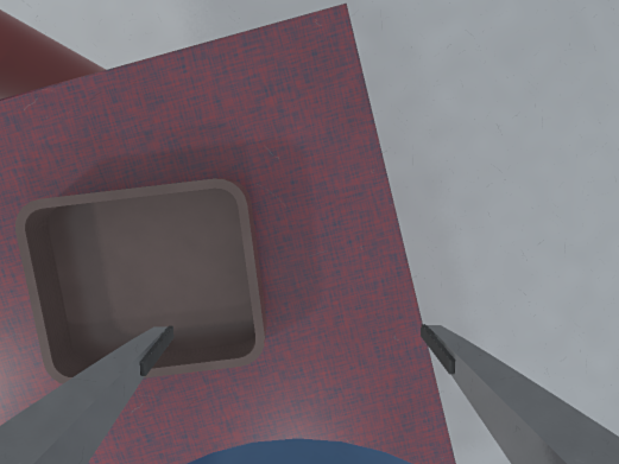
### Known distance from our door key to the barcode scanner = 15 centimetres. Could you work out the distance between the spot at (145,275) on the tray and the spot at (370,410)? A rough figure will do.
My estimate is 25 centimetres.

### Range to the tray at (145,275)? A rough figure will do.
Roughly 34 centimetres.

